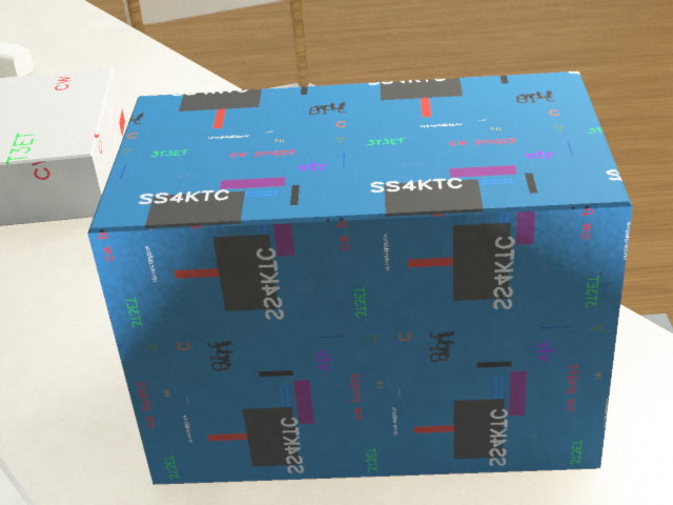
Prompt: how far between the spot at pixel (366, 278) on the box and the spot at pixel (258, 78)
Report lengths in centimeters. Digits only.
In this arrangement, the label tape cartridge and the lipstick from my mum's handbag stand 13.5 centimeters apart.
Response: 350.1

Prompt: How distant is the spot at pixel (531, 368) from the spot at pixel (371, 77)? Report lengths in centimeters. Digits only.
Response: 342.2

